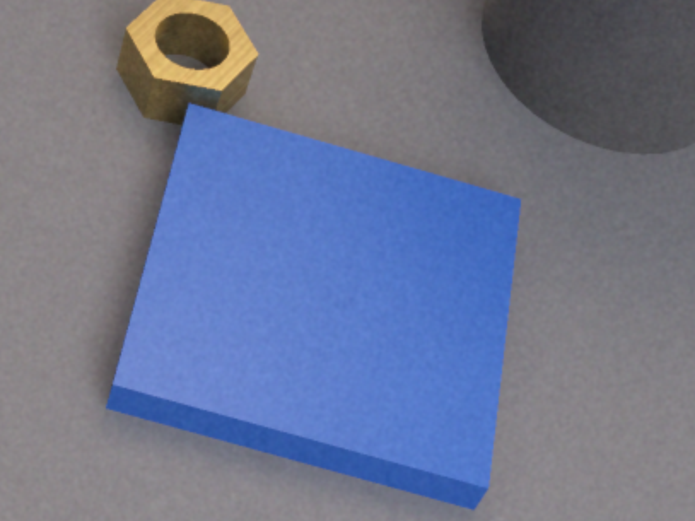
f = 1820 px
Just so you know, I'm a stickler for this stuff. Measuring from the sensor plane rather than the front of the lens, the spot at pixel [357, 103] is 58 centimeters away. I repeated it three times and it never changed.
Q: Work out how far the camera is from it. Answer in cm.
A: 58 centimetres
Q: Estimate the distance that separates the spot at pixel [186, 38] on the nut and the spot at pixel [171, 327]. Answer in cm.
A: 11.3 centimetres
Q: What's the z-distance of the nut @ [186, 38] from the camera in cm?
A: 56.7 centimetres
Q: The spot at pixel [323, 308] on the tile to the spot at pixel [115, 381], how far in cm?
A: 6.7 centimetres
